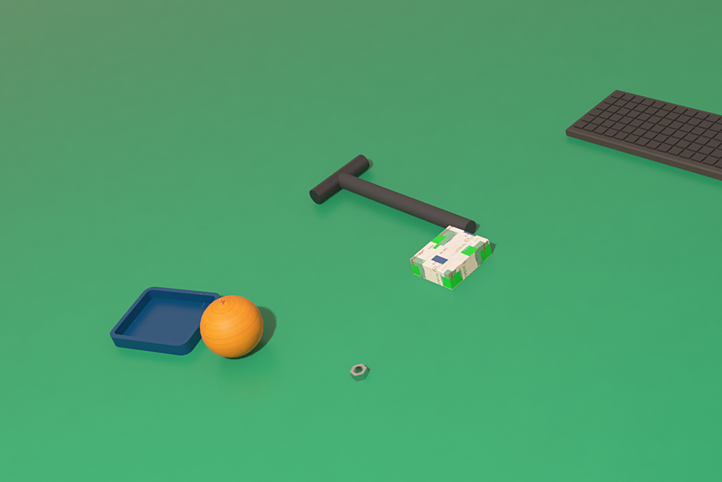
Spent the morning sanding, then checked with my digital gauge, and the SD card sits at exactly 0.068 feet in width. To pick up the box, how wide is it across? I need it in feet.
0.3

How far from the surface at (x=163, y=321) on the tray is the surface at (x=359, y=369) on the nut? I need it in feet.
1.1

